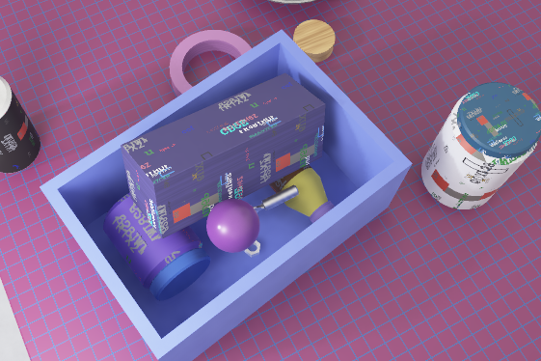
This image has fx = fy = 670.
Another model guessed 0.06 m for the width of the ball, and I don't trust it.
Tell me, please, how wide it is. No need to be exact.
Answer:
around 0.05 m
